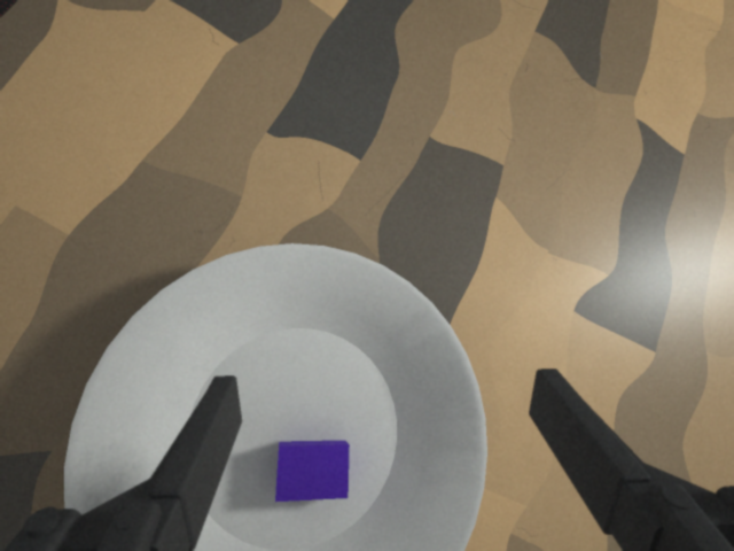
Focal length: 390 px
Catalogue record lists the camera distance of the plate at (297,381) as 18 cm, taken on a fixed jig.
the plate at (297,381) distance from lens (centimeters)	18
